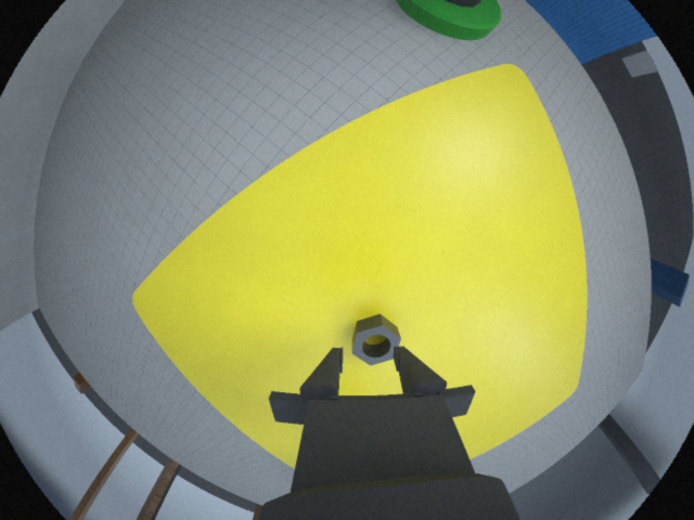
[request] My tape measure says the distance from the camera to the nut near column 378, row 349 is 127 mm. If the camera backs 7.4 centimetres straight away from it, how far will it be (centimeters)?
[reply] 20.1 centimetres
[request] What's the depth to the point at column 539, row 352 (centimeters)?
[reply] 13.7 centimetres
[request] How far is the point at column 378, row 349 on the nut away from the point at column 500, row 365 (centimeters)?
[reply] 10 centimetres
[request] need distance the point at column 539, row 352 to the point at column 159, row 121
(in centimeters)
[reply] 31.8 centimetres
